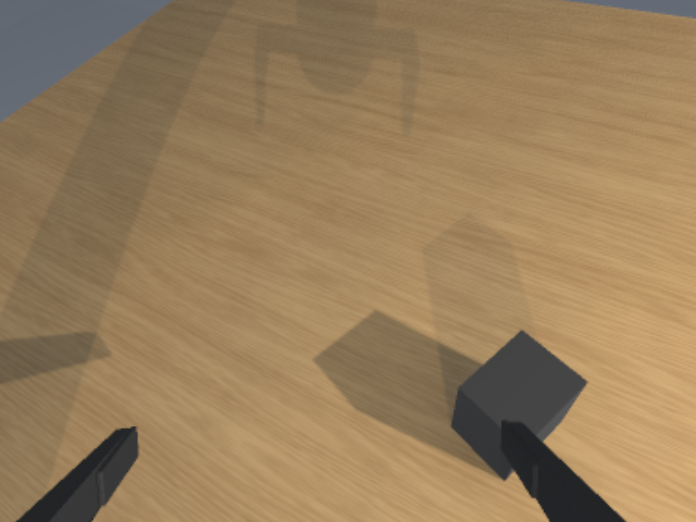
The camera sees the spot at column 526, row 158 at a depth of 383mm.
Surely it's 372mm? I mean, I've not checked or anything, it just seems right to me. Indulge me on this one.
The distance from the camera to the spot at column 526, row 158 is 383mm.
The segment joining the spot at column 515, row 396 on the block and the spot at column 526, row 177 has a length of 200mm.
